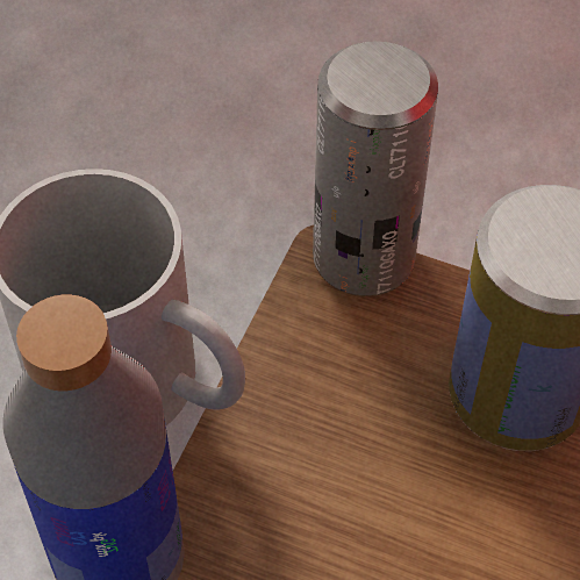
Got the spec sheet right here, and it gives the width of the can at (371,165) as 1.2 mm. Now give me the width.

Roughly 51 mm. The 1.2 mm figure must have the wrong number or unit.

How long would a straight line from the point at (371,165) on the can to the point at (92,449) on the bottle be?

193 mm.

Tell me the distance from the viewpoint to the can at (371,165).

563 mm.

